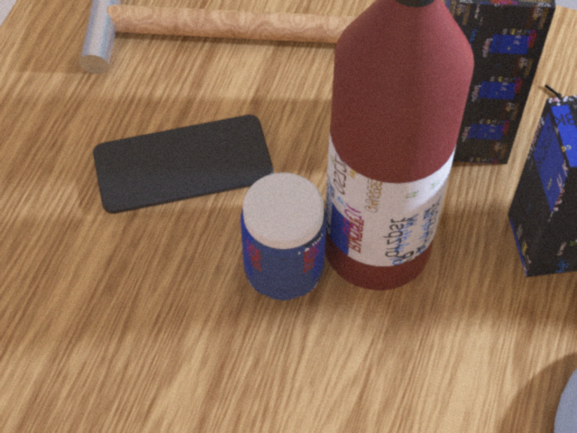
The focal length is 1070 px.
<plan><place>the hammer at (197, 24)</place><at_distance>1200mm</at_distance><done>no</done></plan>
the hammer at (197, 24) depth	969mm
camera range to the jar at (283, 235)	767mm
